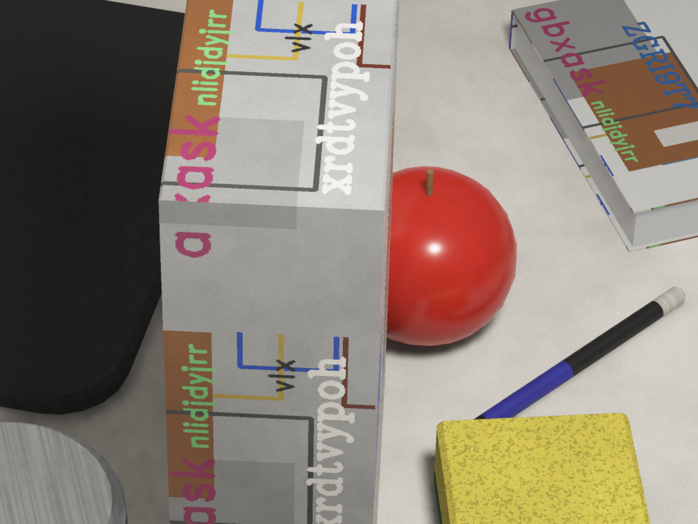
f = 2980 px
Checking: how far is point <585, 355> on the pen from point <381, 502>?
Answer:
About 98 mm
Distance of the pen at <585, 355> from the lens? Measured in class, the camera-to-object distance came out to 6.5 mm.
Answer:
It looks closer to 1060 mm, so I'd double-check that 6.5 mm.
